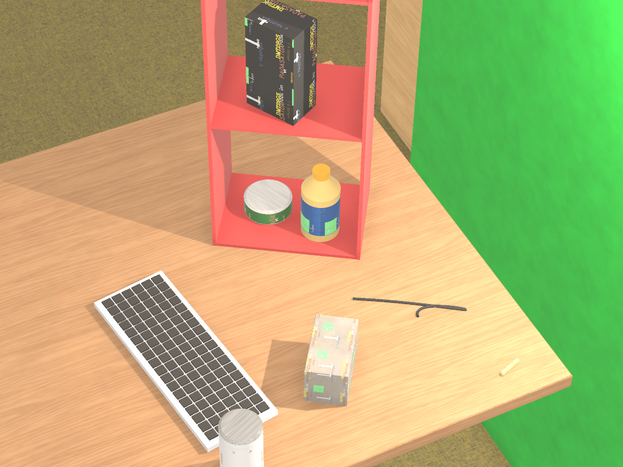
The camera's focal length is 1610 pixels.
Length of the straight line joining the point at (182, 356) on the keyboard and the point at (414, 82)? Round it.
Roughly 1.6 metres in a straight line.
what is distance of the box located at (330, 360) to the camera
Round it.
Depth: 2.5 metres.
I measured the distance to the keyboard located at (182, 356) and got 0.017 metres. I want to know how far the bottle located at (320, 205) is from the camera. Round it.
Looks like 2.7 metres.
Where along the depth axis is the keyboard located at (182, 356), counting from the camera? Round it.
I think there's been a mix-up: it looks like 2.6 metres, not 0.017 metres.
